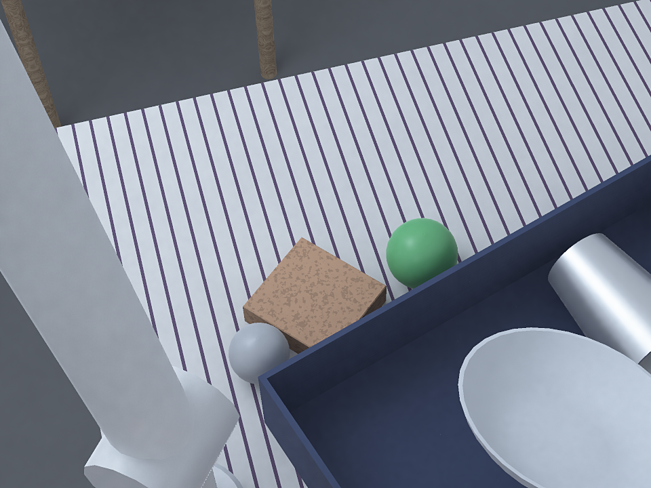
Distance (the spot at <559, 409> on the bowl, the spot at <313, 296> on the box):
211 millimeters
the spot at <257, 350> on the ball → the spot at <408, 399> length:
121 millimeters
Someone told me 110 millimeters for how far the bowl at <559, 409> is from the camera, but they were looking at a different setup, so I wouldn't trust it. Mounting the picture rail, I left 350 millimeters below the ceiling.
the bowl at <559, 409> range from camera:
844 millimeters
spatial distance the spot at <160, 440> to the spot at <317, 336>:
255 millimeters
